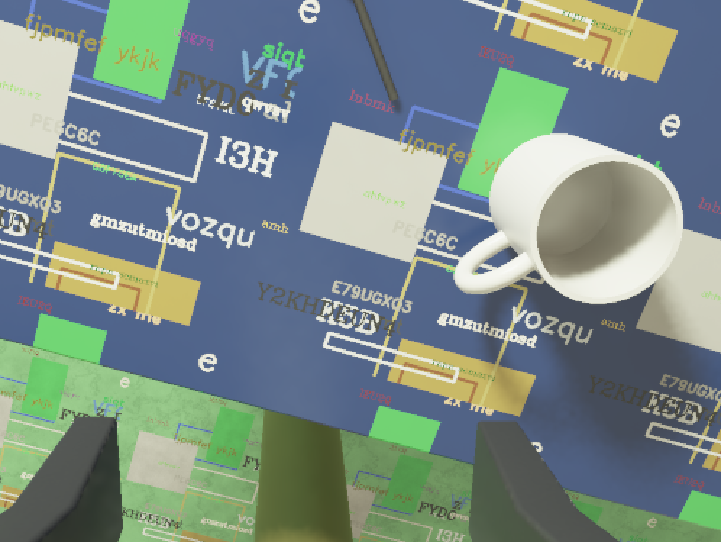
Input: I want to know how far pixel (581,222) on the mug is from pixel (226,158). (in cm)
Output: 20.5cm.
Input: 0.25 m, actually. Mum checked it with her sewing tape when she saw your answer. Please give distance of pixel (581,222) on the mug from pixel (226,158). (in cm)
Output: 25cm.
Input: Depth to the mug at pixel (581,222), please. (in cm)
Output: 56cm.
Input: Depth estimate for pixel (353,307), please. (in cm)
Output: 57cm.
